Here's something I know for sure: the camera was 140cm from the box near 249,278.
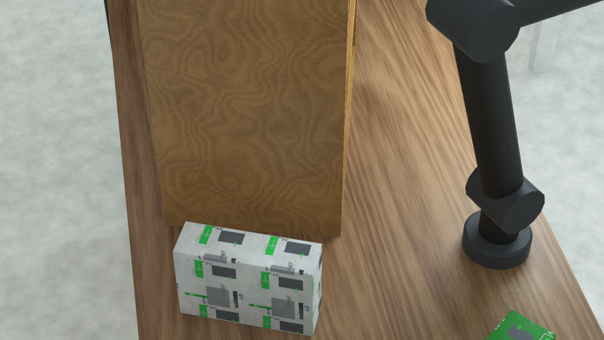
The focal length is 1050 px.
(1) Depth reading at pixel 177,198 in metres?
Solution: 1.57
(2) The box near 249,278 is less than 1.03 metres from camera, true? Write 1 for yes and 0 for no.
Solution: 0
